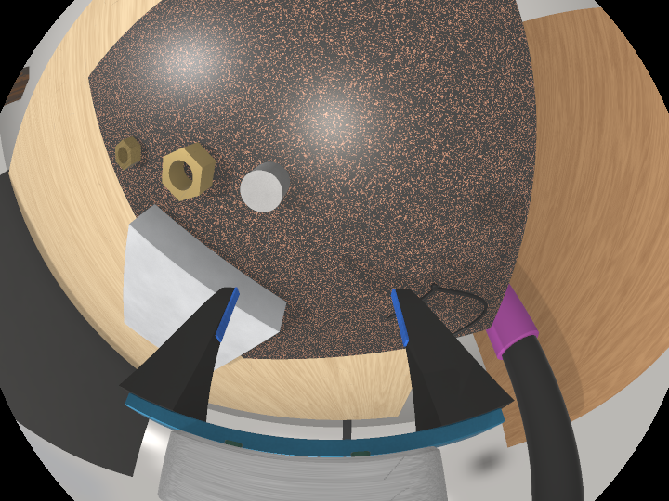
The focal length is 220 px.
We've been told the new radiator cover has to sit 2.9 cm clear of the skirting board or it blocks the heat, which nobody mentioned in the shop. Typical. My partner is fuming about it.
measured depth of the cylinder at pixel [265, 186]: 13.7 cm
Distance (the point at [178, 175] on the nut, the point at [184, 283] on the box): 9.4 cm
